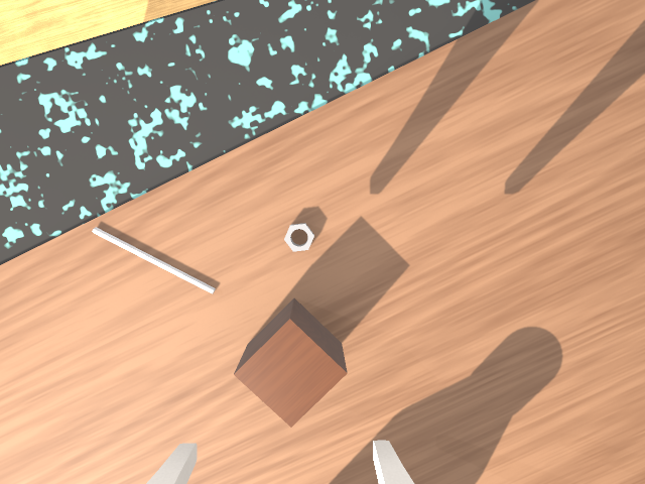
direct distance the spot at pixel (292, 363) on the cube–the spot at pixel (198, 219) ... 3 inches
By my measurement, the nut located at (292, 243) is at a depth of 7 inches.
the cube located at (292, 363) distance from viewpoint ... 6 inches
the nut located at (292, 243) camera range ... 7 inches
